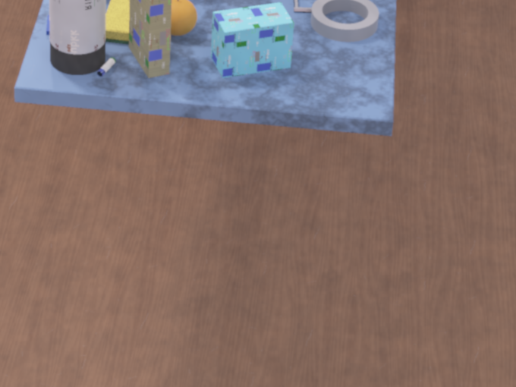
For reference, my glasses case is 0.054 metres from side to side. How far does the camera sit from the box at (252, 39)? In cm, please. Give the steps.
True size ≈ 12.9 cm
Opposite edges: (211, 45), (292, 34)
Size in the image = √((292 − 211)² + (45 − 34)²) = 82 px
Focal length ≈ 1790 px
Depth = focal length × true size ÷ size in the image = 1790 × 12.9 ÷ 82 = 281.6 cm
